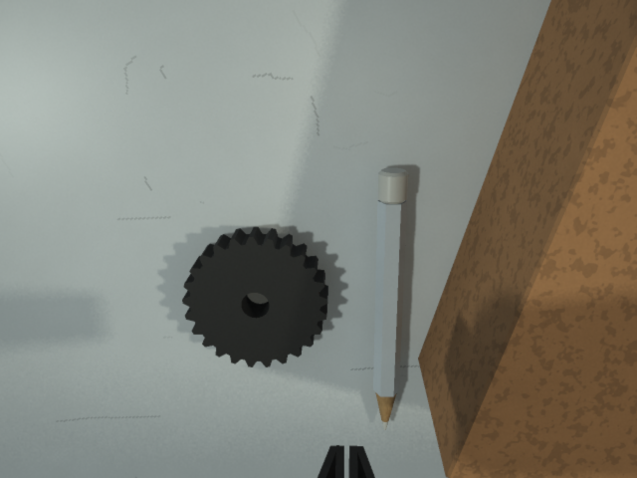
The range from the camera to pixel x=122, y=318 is 0.208m.
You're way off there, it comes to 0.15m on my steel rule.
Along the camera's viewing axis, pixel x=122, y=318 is 0.15m out.
